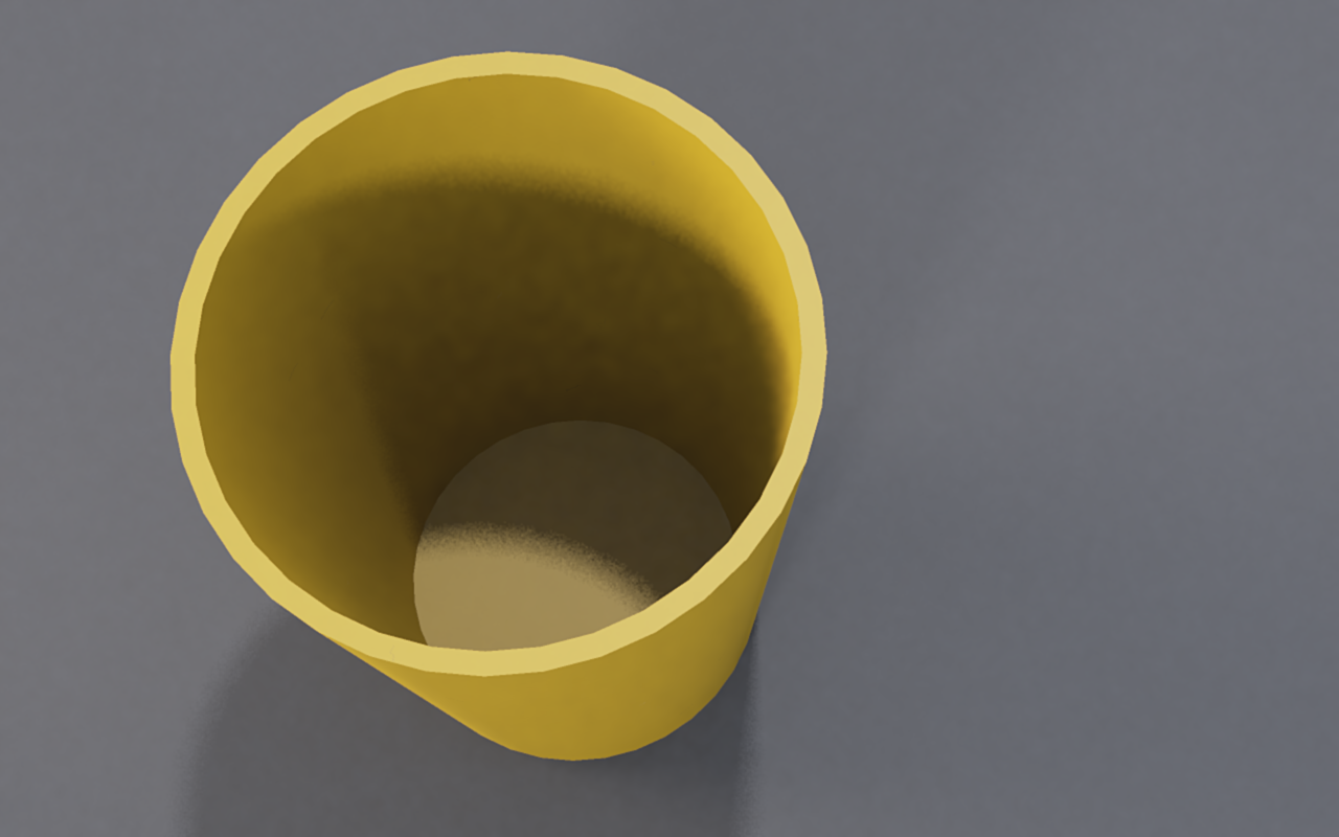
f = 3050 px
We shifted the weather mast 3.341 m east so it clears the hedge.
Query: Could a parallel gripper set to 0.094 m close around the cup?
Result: Yes.
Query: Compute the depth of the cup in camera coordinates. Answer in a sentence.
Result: The depth is 0.467 m.
